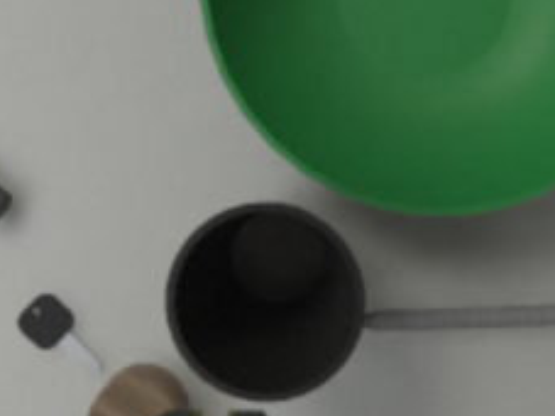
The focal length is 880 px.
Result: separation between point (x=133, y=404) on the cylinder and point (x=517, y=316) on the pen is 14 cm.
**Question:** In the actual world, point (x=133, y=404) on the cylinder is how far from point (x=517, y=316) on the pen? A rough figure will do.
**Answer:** 14 cm

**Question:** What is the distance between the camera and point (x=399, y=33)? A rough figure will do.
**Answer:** 31 cm

